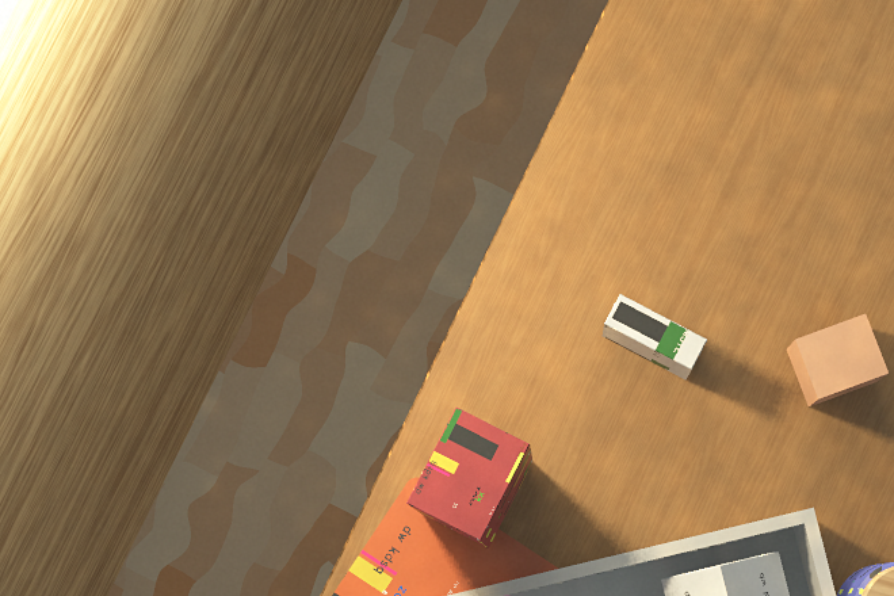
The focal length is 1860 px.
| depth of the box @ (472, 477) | 4.7 feet |
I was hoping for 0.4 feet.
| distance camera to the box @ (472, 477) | 4.7 feet |
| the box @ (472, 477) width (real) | 0.2 feet |
